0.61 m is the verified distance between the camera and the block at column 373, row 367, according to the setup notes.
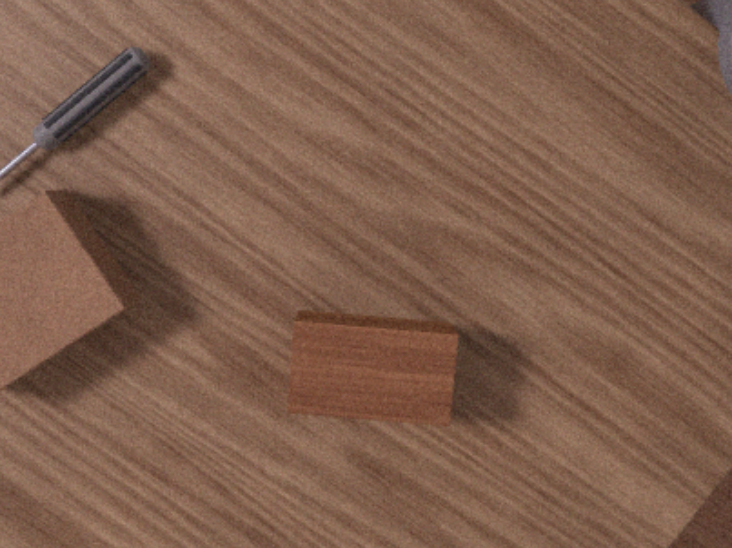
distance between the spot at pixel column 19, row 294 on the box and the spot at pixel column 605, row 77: 0.44 m
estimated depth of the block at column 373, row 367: 0.61 m
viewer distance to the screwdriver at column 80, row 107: 0.617 m
